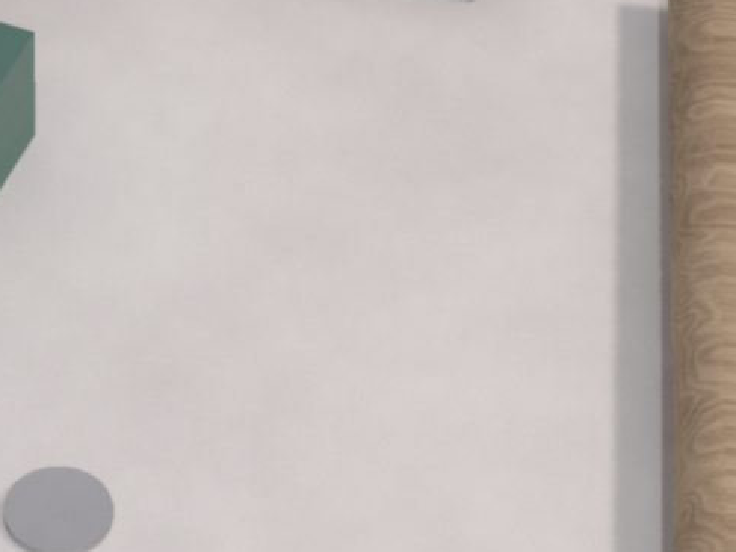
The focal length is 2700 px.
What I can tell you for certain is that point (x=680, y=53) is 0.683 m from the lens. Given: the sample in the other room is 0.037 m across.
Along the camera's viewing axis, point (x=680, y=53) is 0.683 m out.
